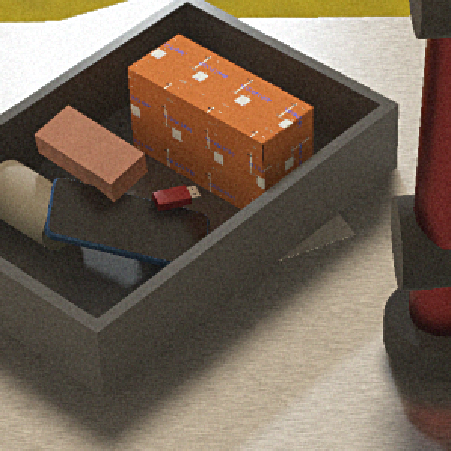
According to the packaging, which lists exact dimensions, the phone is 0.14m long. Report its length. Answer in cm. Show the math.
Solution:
Real size = 14.0 cm (as stated)
Answer: 14.0 cm
